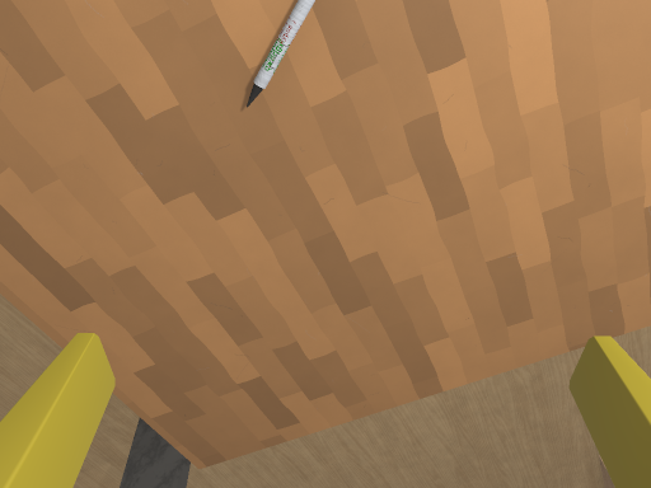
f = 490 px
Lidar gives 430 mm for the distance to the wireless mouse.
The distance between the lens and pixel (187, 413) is 483 mm.
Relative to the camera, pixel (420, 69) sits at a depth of 303 mm.
